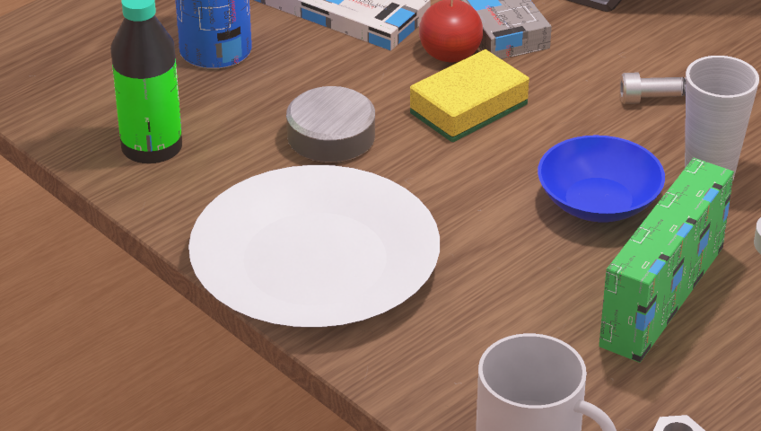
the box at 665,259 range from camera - 1.61 meters
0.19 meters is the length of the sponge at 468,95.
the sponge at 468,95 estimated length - 0.19 meters
